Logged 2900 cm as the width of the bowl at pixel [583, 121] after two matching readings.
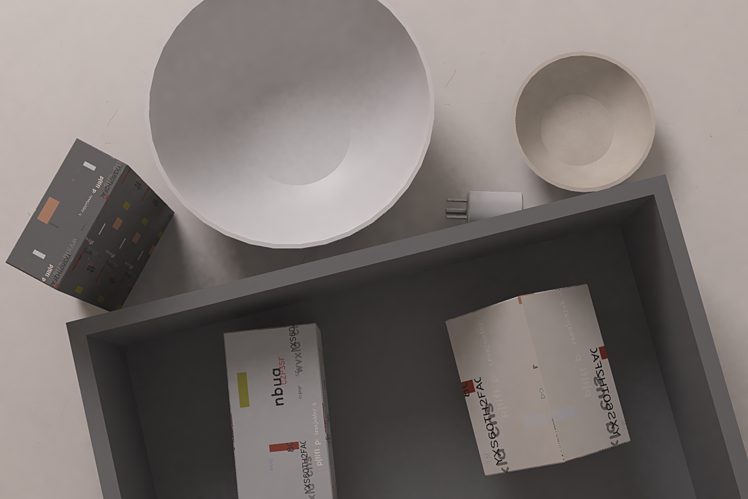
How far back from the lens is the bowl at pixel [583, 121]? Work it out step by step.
2900 cm can't be right, so I'll go by the picture.
Physical size ~ 10.5 cm
Edge pixels: (532, 71), (633, 172)
Size in the image = sqrt((633 - 532)**2 + (172 - 71)**2) = 143 px
Focal length ~ 1220 px
Distance from the camera = focal length * physical size / size in the image = 1220 * 10.5 / 143 = 89.6 cm
